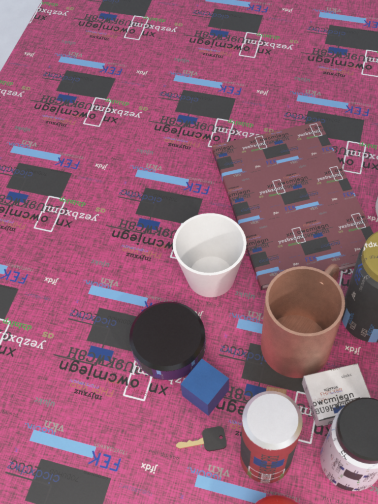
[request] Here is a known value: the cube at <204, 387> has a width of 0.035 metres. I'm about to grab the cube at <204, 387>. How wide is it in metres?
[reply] The true width of the cube at <204, 387> is 0.035 m.
